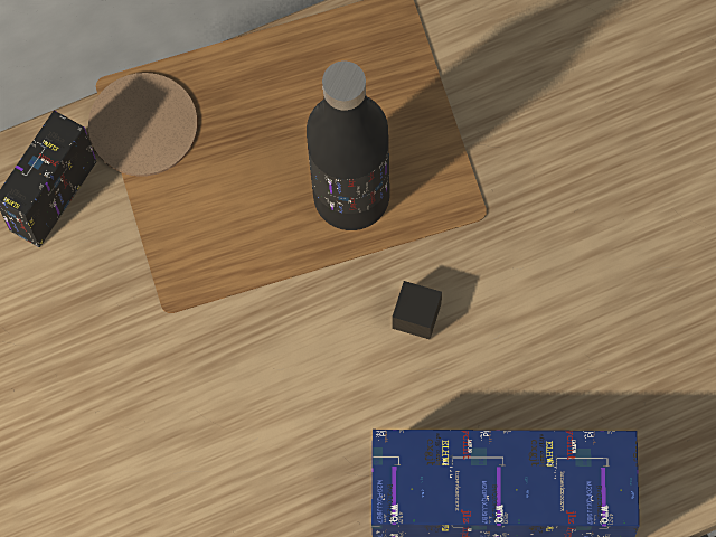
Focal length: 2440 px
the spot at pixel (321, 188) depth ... 6 feet
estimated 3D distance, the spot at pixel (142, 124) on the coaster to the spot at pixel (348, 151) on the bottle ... 0.8 feet
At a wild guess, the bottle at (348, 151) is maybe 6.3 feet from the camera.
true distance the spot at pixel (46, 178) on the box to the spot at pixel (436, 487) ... 1.2 feet
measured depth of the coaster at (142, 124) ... 6.3 feet
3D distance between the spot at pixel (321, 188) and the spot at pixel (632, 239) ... 0.8 feet
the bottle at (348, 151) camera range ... 5.7 feet
